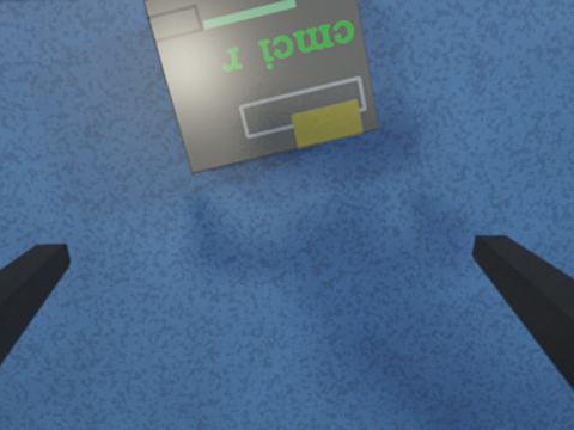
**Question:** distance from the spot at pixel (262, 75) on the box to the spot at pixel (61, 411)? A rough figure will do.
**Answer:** About 23 centimeters.

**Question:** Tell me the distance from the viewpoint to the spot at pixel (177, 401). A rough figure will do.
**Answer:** About 27 centimeters.

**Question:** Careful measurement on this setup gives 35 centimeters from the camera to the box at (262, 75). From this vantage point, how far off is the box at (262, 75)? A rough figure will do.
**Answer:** 35 centimeters.

